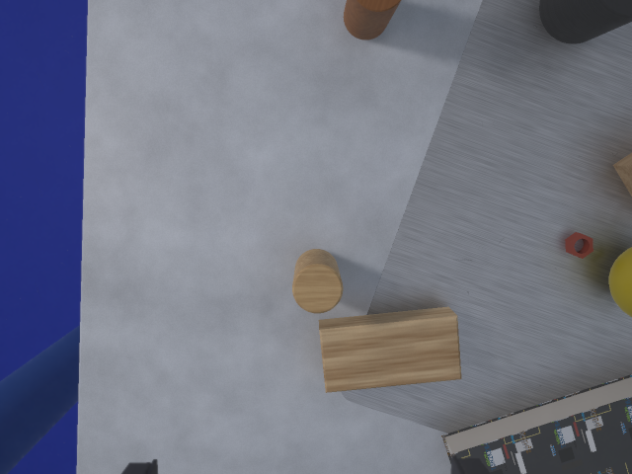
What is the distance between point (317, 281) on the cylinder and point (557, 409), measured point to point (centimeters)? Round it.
21 cm

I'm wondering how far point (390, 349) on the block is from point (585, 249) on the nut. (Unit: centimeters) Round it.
16 cm

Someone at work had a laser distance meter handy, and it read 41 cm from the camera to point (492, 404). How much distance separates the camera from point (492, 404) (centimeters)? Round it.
41 cm

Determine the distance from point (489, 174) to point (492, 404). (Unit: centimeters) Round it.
17 cm

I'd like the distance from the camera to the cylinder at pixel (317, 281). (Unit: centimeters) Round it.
33 cm

